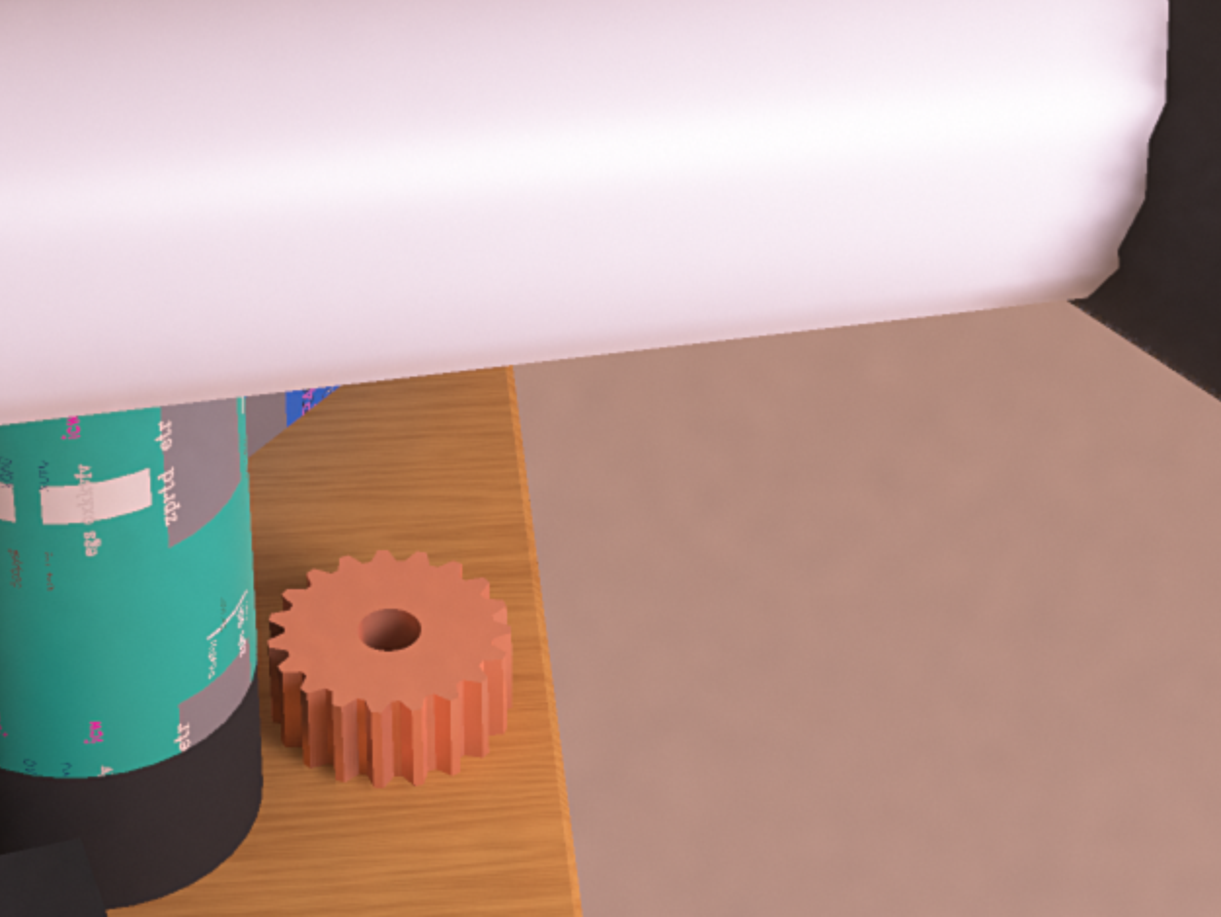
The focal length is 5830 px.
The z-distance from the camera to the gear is 130 centimetres.
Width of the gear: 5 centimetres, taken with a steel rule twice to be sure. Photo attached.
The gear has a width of 5 centimetres.
